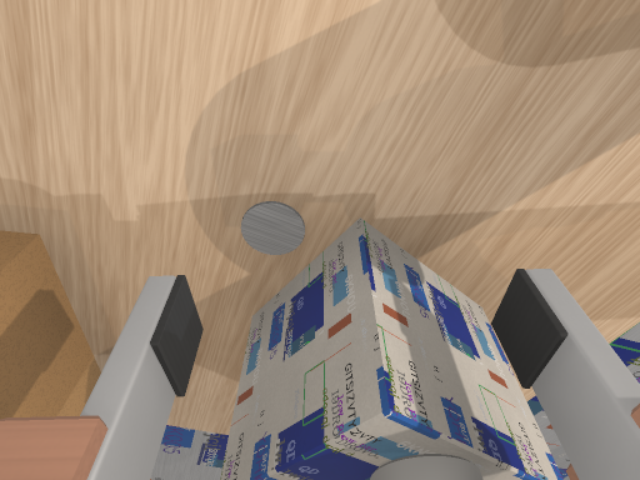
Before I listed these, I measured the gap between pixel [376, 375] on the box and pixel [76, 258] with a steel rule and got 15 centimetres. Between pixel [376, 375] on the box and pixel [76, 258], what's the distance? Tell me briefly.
It's 15 centimetres.

